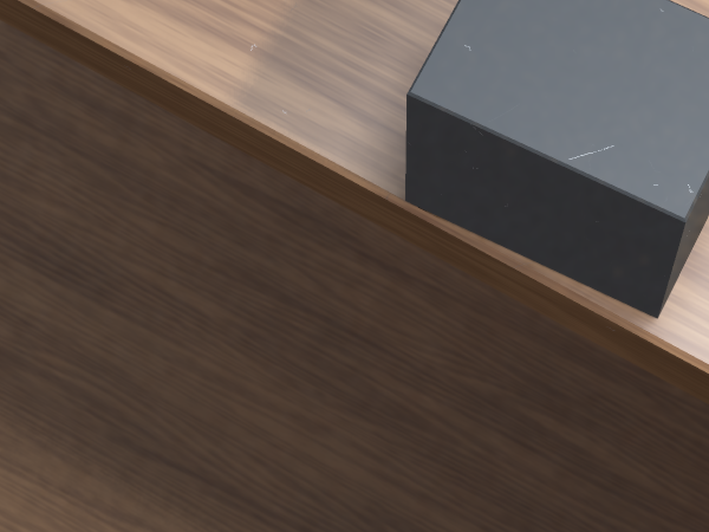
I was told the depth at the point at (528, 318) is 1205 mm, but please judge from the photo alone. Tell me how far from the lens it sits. approximately 1527 mm
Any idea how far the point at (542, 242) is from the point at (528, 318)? approximately 752 mm
